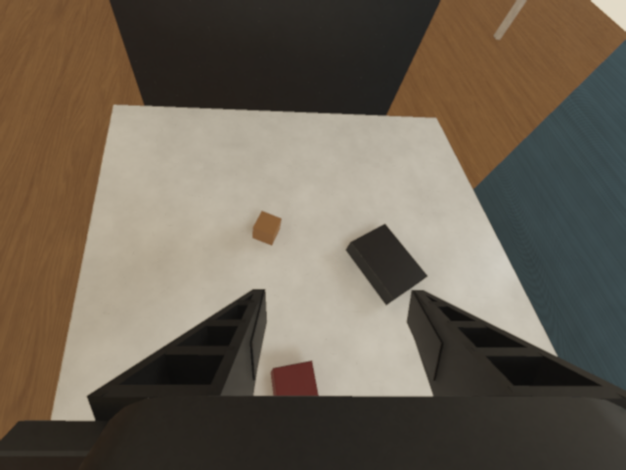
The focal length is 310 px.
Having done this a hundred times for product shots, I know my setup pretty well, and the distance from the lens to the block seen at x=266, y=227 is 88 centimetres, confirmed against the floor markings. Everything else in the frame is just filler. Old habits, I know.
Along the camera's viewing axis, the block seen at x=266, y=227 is 88 centimetres out.
